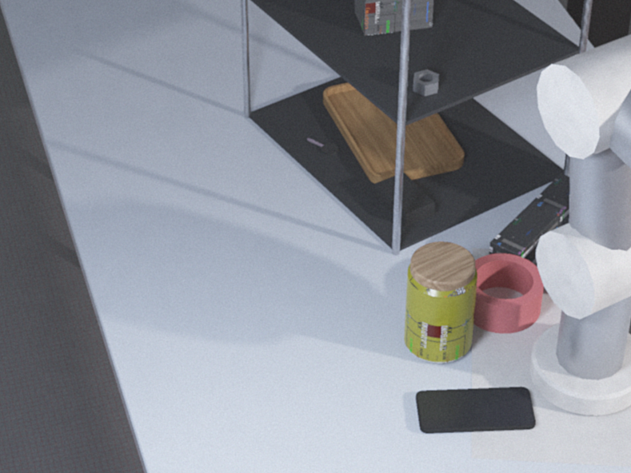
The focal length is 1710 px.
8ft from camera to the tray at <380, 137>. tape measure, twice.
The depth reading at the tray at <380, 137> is 8ft.
